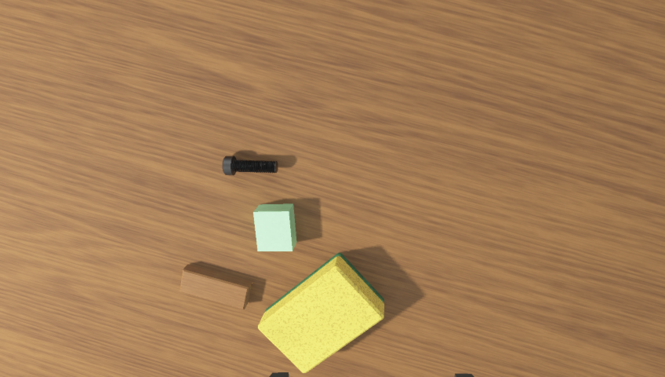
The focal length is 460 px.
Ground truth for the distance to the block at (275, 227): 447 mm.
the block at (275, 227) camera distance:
447 mm.
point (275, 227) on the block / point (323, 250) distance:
59 mm.
